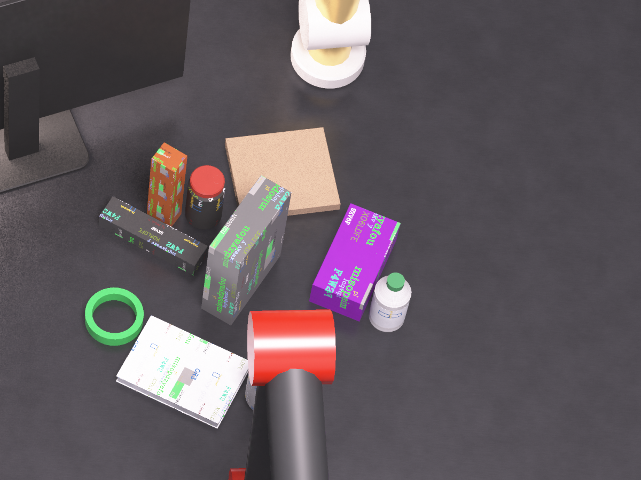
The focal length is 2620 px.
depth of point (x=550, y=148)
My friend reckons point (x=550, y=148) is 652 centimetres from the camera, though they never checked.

475 centimetres

